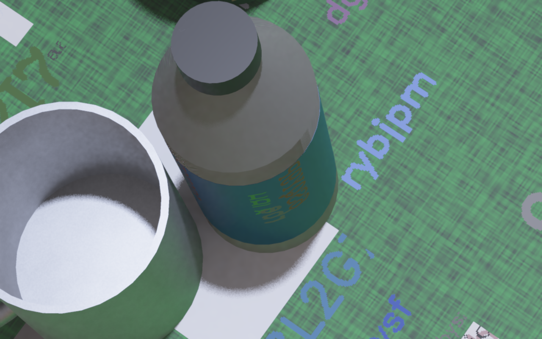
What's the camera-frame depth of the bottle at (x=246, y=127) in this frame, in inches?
25.4 inches
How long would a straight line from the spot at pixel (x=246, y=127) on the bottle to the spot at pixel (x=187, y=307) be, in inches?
5.9 inches
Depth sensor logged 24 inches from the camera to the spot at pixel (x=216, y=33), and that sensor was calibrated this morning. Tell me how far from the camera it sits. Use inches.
24 inches
